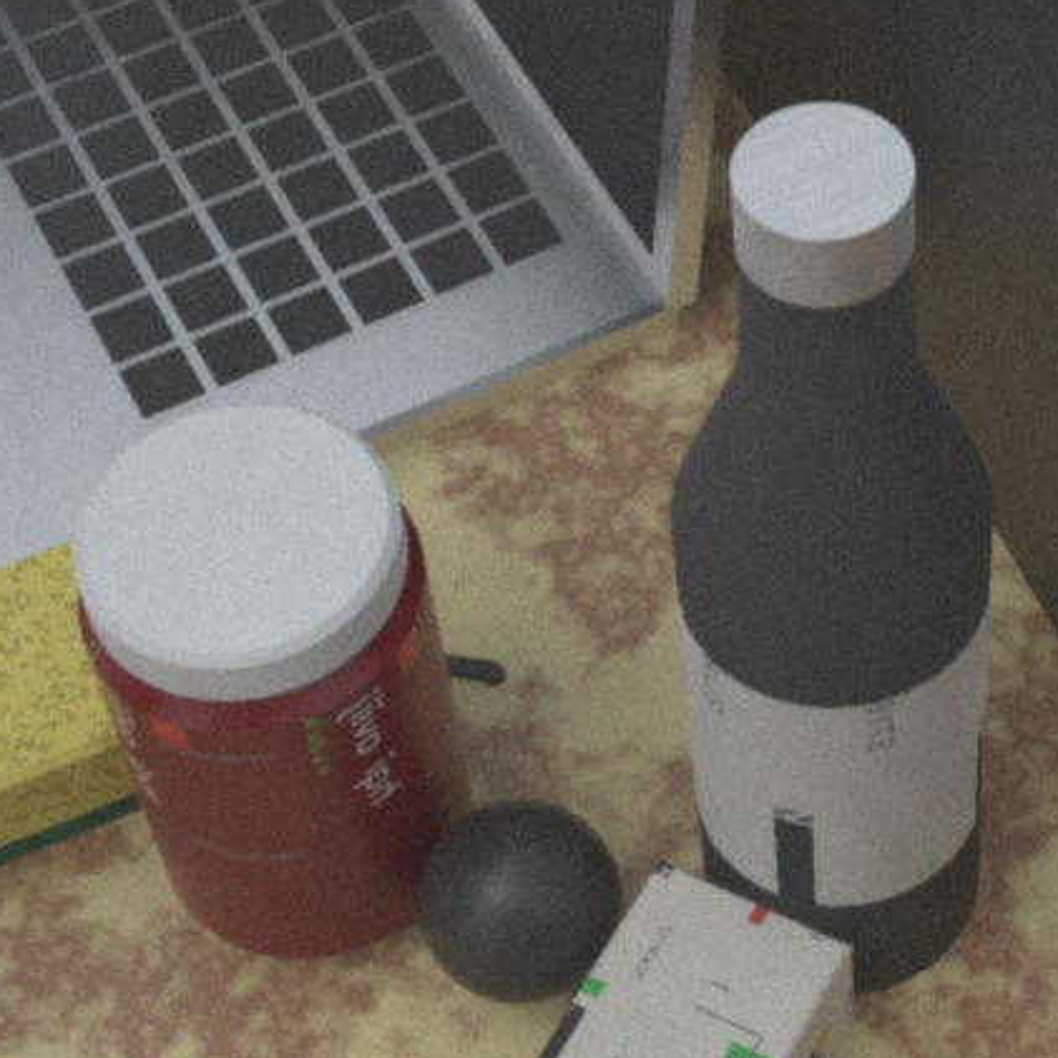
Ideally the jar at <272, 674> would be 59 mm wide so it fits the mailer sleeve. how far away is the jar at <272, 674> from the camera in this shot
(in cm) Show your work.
True size: about 6.5 cm
Edge pixels: (120, 738), (436, 623)
Apparent size = sqrt((436 - 120)^2 + (738 - 623)^2) = 336 px
Focal length: about 3220 px
Distance = focal length * true size / apparent size = 3220 * 6.5 / 336 = 62.3 cm
